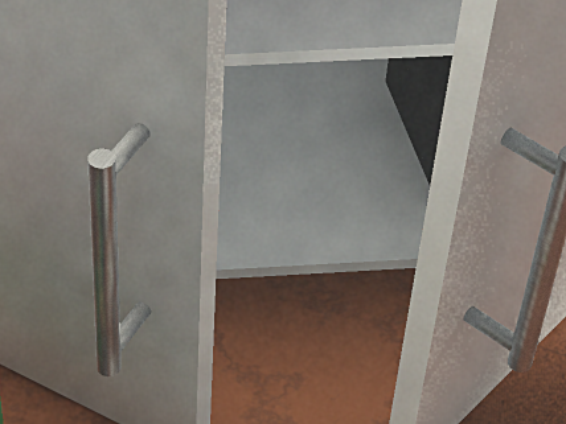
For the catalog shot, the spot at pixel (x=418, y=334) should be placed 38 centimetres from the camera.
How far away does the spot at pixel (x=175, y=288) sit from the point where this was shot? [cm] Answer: 73 centimetres
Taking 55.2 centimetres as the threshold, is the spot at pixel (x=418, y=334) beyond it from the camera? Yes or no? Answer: yes
